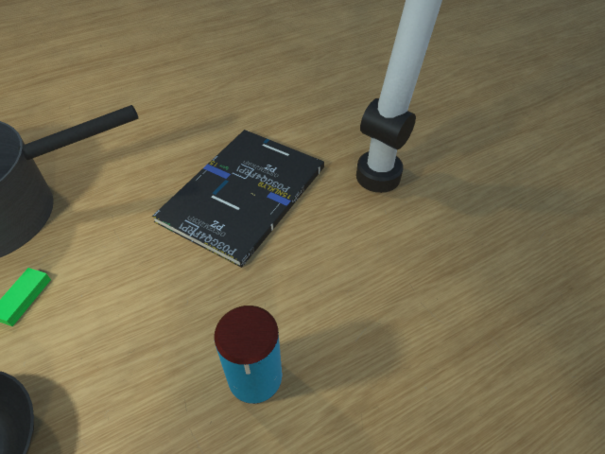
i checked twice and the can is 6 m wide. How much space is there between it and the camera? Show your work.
6 m can't be right, so I'll go by the picture.
Real size ≈ 6.1 cm
Edge pixels: (219, 357), (279, 352)
Apparent size = √((279 − 219)² + (357 − 352)²) = 60 px
Focal length ≈ 450 px
Depth = focal length × real size / apparent size = 450 × 6.1 / 60 = 45.8 cm
